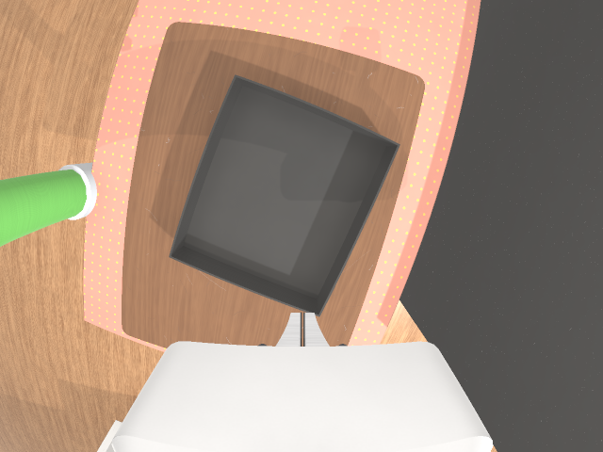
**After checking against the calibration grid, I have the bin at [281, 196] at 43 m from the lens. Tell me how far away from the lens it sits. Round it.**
About 43 centimetres, going by the photo. Is 43 m a typo?

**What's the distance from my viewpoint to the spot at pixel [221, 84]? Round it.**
Approx. 39 centimetres

